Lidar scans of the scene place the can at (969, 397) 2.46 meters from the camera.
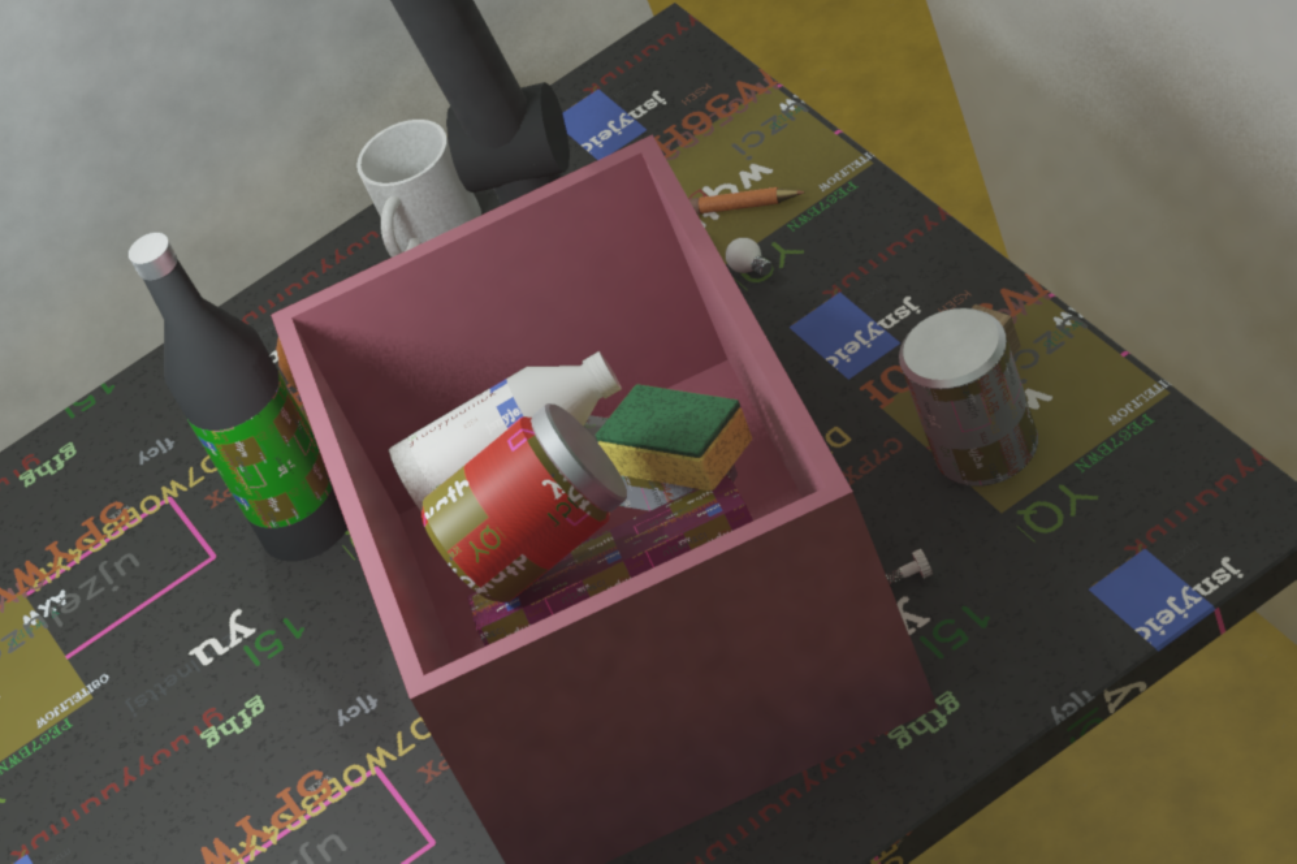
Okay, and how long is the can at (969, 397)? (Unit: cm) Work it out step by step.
Depth = 246.0 cm, as given
Edge pixels: (940, 312), (996, 481)
Size in the image = sqrt((996 - 940)**2 + (481 - 312)**2) = 178 px
Focal length ~ 3100 px
Actual size = depth * size in the image / focal length = 246.0 * 178 / 3100 = 14.1 cm
